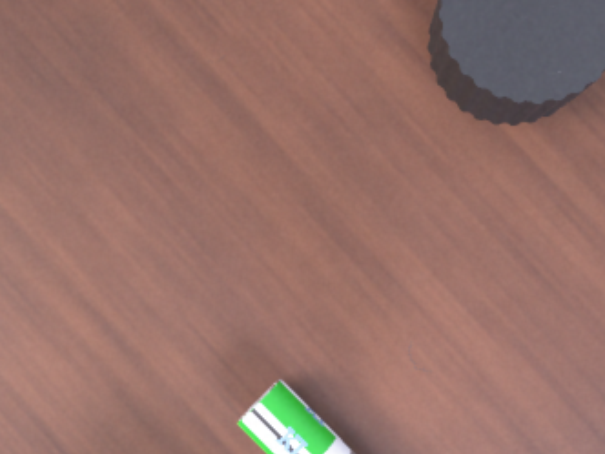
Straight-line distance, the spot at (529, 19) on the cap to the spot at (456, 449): 12 centimetres.
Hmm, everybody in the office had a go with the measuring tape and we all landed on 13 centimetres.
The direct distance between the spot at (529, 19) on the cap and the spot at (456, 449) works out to 13 centimetres.
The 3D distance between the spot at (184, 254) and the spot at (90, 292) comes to 3 centimetres.
